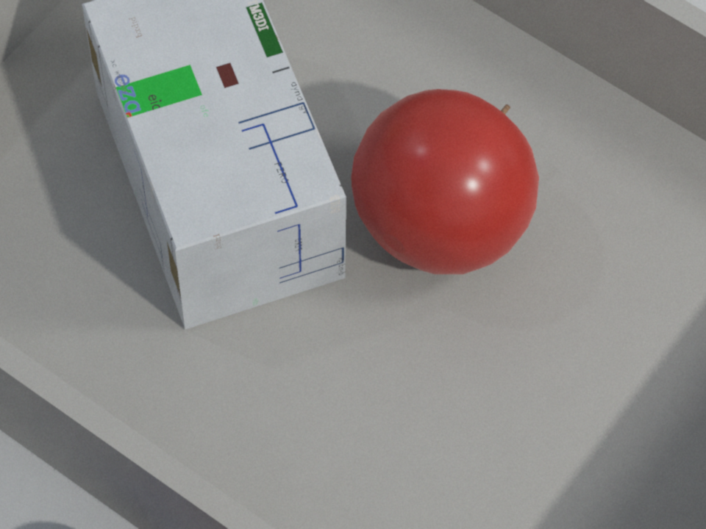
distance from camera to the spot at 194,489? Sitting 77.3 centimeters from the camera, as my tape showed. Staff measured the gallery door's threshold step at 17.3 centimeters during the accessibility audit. 77.3 centimeters.
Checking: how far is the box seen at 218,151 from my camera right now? Around 83.5 centimeters.
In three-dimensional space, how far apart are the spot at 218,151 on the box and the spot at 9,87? Around 12.6 centimeters.
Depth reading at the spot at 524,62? Around 92.8 centimeters.
